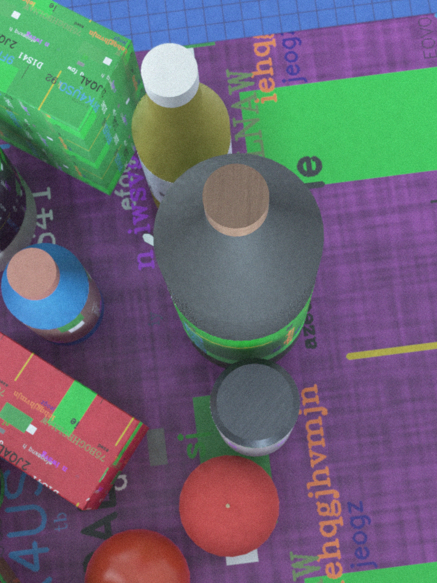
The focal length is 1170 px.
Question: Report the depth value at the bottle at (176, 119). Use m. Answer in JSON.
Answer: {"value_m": 0.65}

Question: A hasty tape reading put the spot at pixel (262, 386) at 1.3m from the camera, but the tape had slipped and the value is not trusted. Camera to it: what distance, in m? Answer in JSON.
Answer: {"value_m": 0.68}

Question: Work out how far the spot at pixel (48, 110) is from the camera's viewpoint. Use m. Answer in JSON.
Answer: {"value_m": 0.7}

